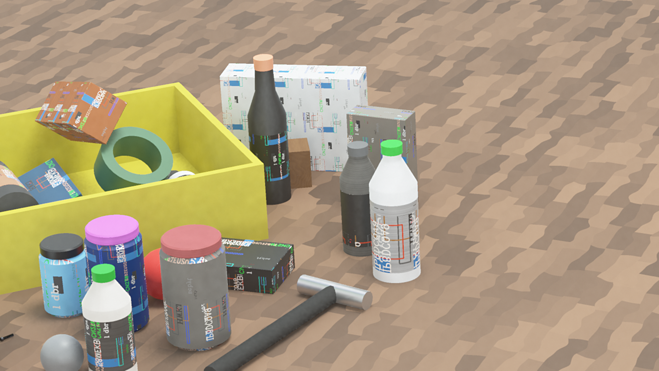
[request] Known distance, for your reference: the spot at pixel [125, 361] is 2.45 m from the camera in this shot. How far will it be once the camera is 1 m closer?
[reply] 1.45 m.
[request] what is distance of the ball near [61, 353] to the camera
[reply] 2.44 m.
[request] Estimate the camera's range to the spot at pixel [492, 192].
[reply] 2.92 m.
